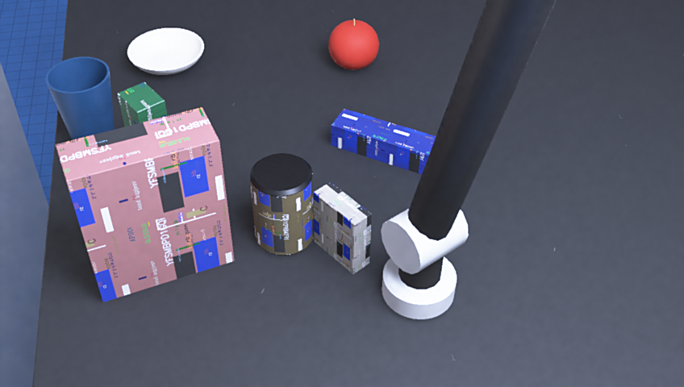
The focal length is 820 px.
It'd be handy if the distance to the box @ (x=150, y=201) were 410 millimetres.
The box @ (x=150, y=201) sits 892 millimetres from the camera.
